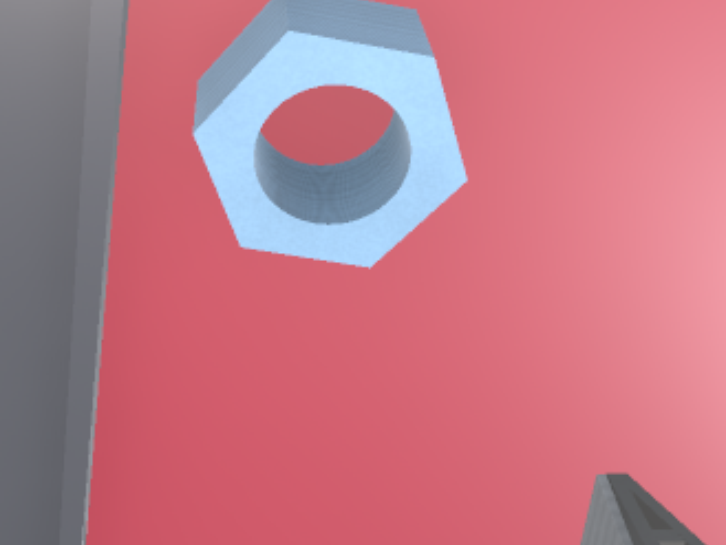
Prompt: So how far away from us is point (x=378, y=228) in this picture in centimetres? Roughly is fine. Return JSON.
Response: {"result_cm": 17}

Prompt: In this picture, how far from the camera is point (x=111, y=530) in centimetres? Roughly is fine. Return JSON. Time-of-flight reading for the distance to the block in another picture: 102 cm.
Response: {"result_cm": 24}

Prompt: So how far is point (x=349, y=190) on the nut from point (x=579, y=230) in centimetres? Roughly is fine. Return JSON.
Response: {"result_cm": 5}

